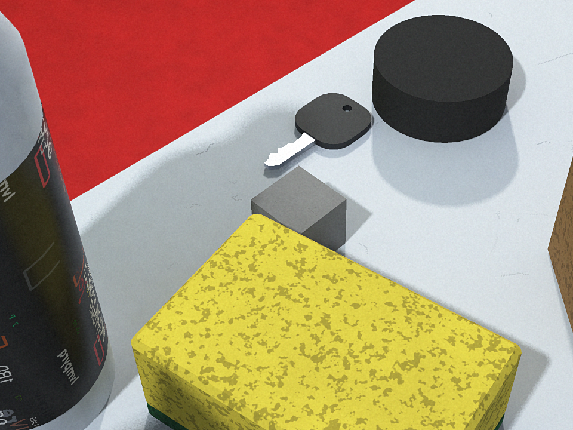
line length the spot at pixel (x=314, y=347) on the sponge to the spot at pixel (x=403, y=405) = 31 millimeters
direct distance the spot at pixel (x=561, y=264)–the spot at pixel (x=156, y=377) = 146 millimeters
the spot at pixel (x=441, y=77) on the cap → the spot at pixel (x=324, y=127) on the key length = 51 millimeters
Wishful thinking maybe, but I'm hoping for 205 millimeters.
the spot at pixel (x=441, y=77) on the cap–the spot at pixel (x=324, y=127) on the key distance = 51 millimeters
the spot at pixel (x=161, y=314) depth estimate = 280 millimeters
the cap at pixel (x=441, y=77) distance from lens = 378 millimeters
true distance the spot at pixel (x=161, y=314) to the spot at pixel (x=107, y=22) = 1434 millimeters
